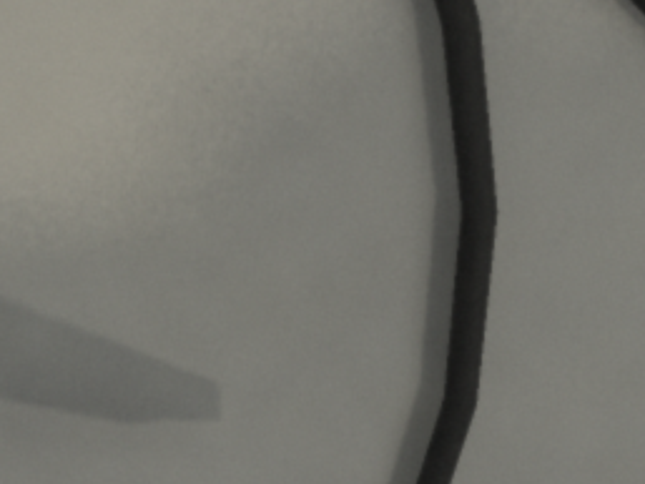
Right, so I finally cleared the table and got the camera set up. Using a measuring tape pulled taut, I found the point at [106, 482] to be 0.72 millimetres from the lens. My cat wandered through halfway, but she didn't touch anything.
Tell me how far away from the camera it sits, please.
0.72 millimetres can't be right. It looks like about 115 millimetres.

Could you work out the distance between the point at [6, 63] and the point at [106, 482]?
57 millimetres

